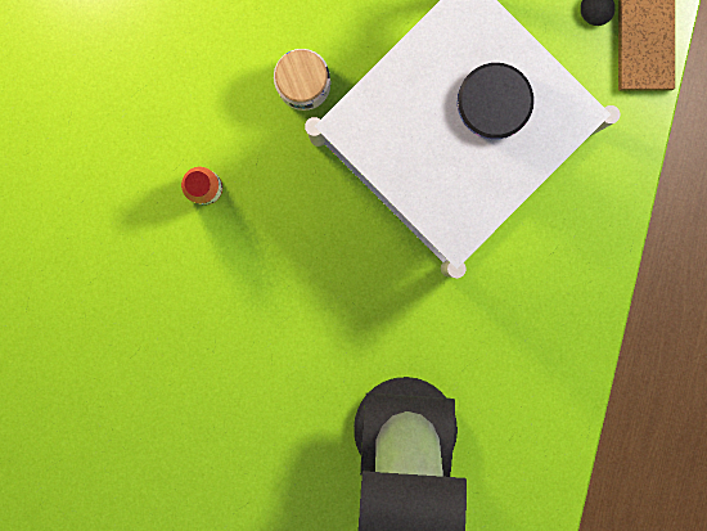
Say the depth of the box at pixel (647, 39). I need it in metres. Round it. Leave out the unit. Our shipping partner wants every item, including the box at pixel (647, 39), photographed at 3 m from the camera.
2.7
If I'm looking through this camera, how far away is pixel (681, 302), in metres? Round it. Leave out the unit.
3.5
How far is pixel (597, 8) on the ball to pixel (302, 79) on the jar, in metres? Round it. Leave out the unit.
0.4
